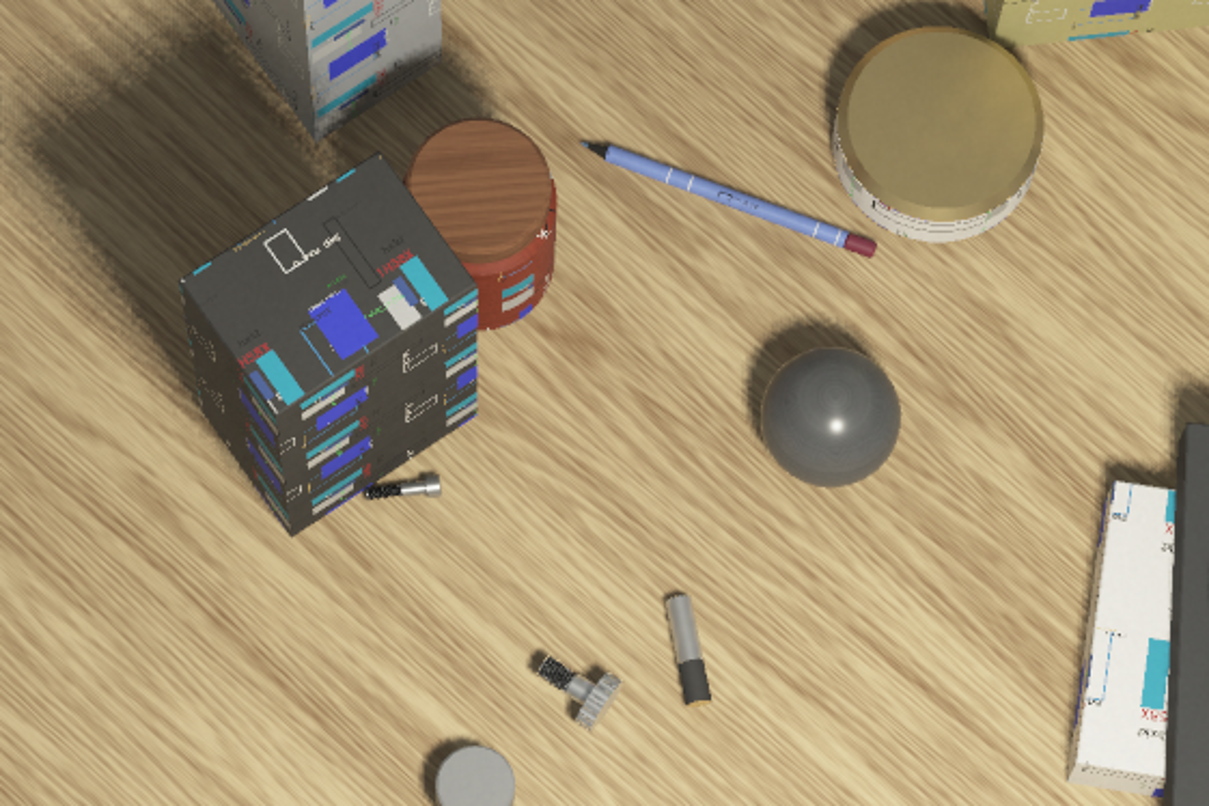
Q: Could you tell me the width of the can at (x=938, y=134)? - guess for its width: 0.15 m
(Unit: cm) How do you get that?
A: Depth ≈ 205.6 cm
Opposite edges: (838, 101), (1035, 166)
Apparent size = √((1035 − 838)² + (166 − 101)²) = 207 px
Focal length ≈ 5040 px
Real size = depth × apparent size / focal length = 205.6 × 207 / 5040 = 8.4 cm
